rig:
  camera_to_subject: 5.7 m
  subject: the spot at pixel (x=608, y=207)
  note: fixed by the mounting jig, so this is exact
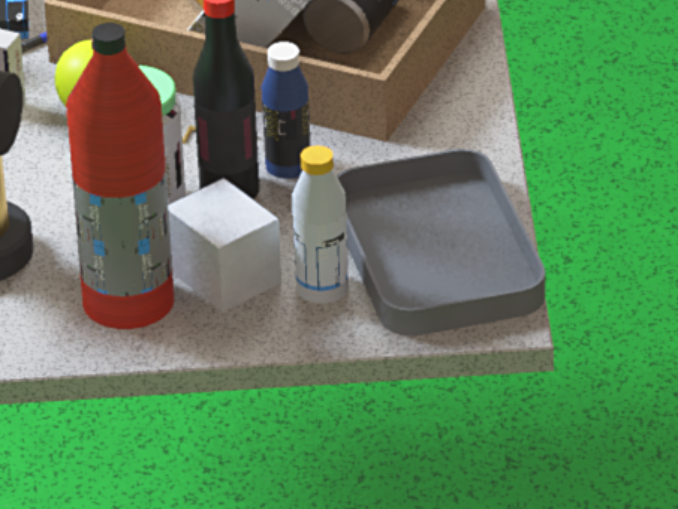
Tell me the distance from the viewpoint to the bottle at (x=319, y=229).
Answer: About 4.26 m
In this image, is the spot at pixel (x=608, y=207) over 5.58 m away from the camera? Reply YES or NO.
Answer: YES
